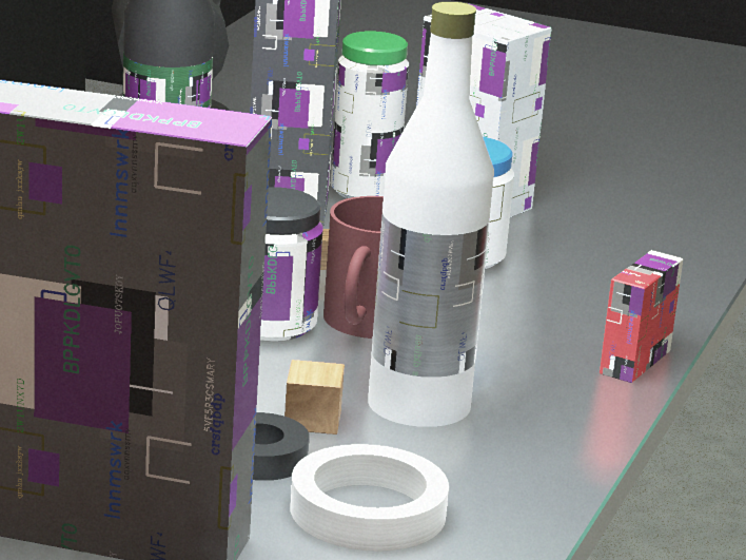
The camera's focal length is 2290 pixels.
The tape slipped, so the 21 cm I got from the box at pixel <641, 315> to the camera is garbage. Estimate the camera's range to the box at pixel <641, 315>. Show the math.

Actual size ~ 10.1 cm
Edge pixels: (631, 382), (649, 253)
Size in pixels = sqrt((649 - 631)**2 + (382 - 253)**2) = 130 px
Depth = focal length * actual size / size in pixels = 2290 * 10.1 / 130 = 177.9 cm
